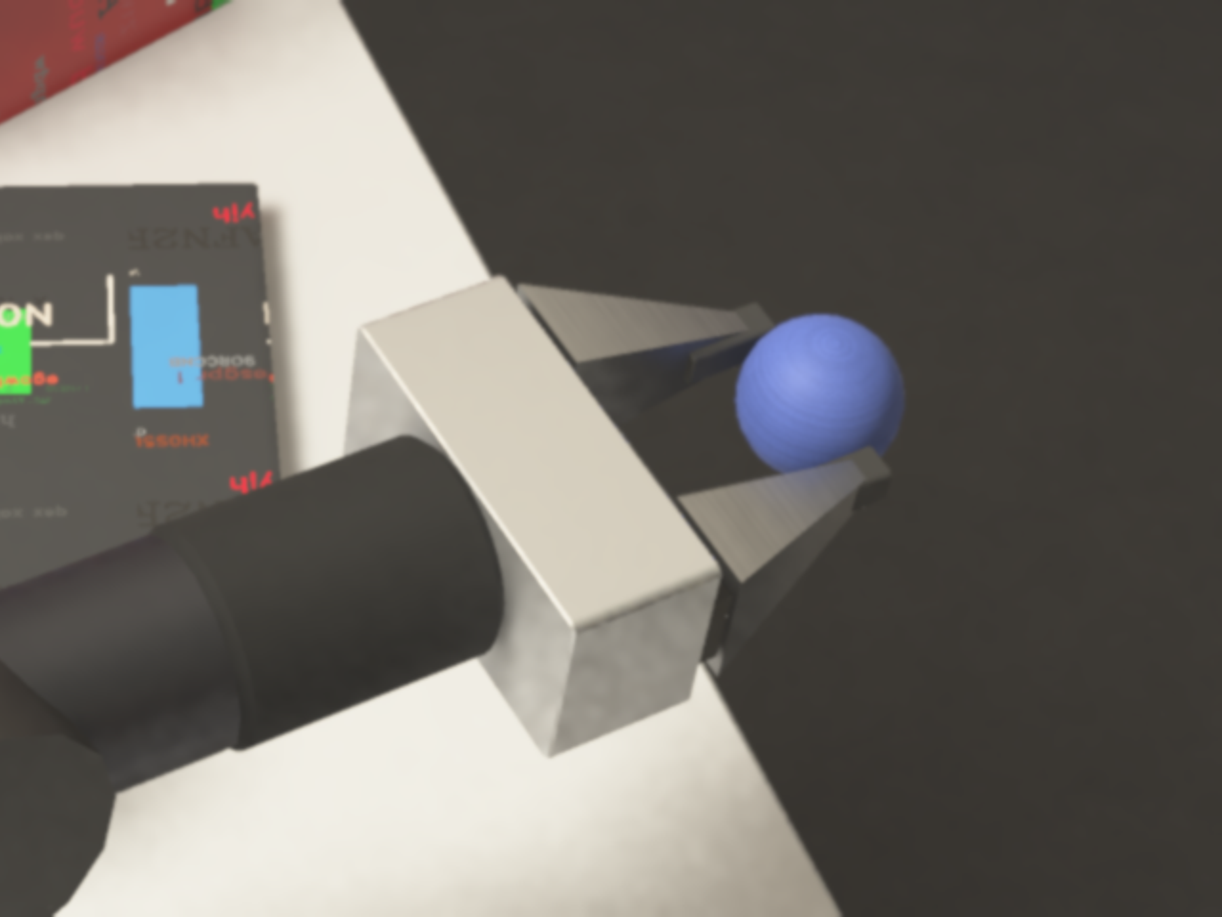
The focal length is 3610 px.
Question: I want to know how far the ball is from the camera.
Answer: 84.1 centimeters.

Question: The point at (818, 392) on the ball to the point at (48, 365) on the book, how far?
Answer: 33.3 centimeters.

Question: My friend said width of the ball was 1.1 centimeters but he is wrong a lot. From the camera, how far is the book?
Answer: 110.3 centimeters.

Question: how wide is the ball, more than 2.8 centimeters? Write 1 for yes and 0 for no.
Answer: 1

